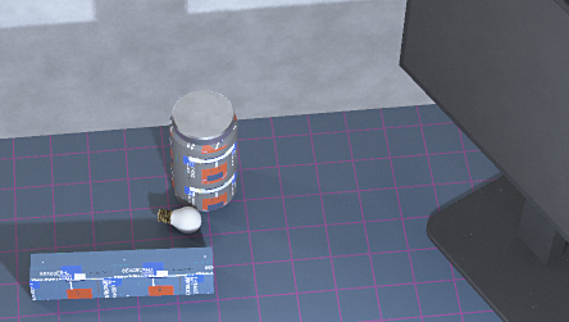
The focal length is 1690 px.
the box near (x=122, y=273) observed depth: 2.02 metres
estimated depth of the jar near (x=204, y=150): 2.02 metres
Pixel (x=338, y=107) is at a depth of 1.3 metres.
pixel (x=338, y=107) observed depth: 1.3 metres
